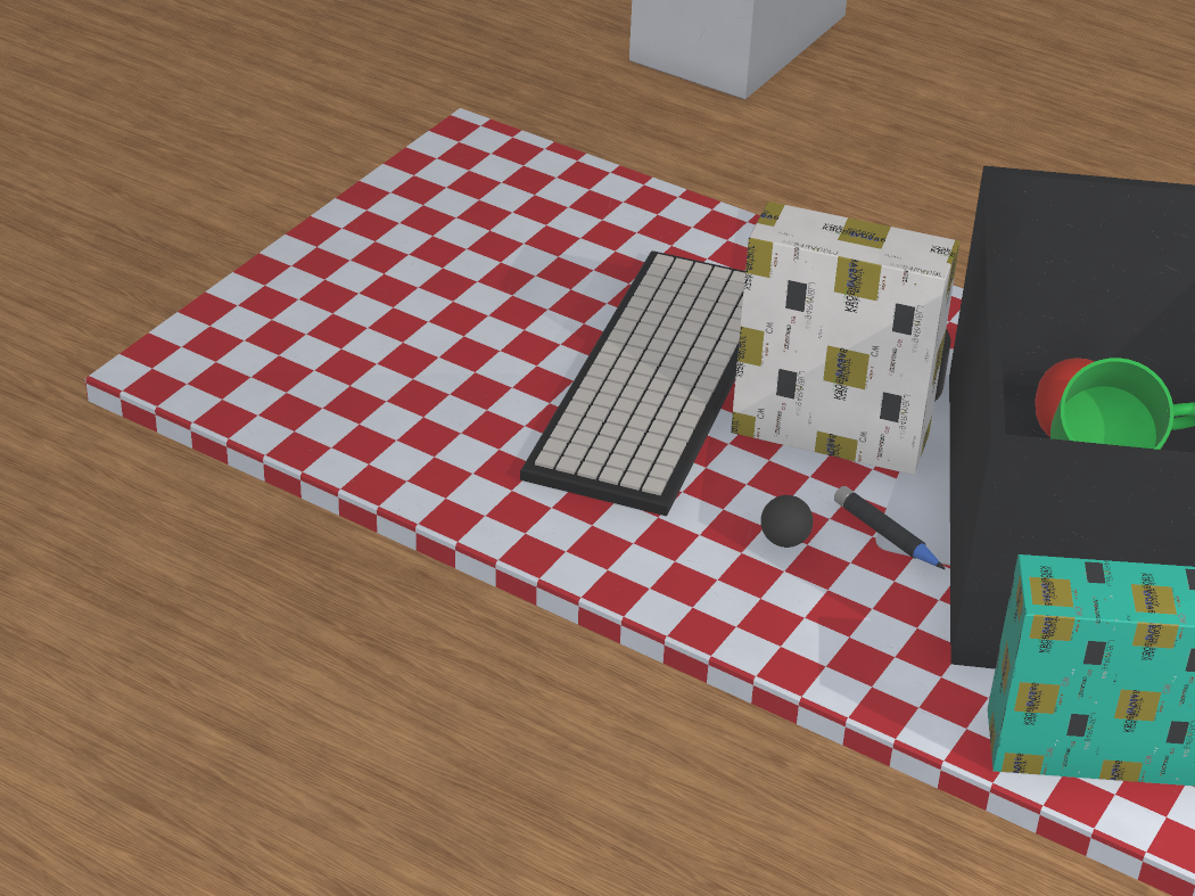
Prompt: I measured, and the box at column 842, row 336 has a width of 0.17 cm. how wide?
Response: I think there's been a mix-up: it looks like 0.17 meters, not 0.17 cm.

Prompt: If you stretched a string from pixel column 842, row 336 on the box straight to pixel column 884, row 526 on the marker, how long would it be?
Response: 0.16 meters

